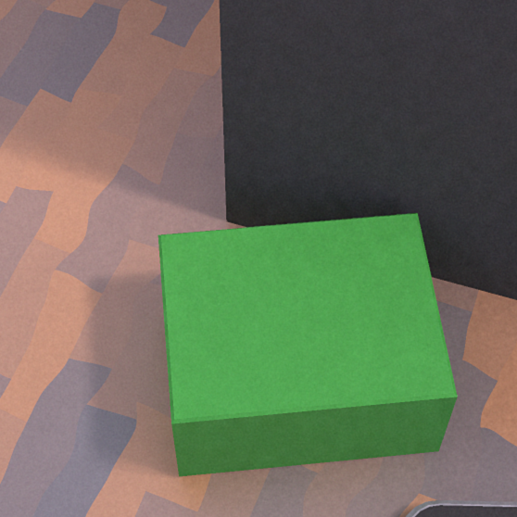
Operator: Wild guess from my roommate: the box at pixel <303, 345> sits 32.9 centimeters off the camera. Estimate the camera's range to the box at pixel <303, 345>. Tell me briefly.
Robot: The range from the camera to the box at pixel <303, 345> is 29.1 centimeters.
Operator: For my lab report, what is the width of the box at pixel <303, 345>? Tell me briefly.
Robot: The box at pixel <303, 345> has a width of 7 centimeters.
